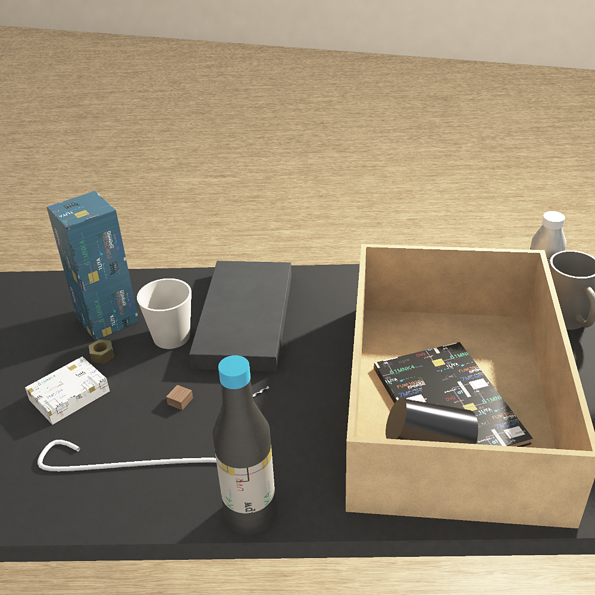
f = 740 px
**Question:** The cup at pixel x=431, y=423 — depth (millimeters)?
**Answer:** roughly 834 mm

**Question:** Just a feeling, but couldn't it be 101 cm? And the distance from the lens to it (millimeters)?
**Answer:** roughly 834 mm

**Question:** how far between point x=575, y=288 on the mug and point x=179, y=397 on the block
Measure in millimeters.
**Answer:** roughly 575 mm

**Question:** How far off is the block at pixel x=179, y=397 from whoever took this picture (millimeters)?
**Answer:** roughly 992 mm

